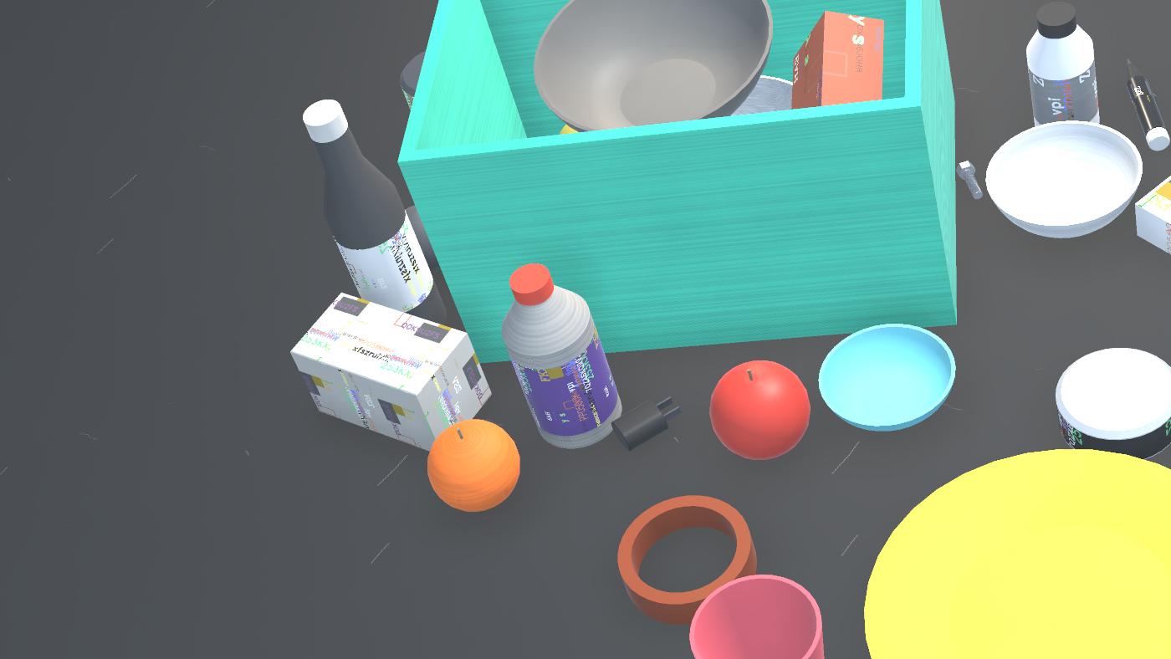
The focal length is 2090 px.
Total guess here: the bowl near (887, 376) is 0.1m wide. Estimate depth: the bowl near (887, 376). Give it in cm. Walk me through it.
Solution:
Physical size ~ 9.8 cm
Edge pixels: (819, 377), (953, 377)
Size in the image = 953 - 819 = 134 px
Distance = focal length * physical size / size in the image = 2090 * 9.8 / 134 = 152.9 cm
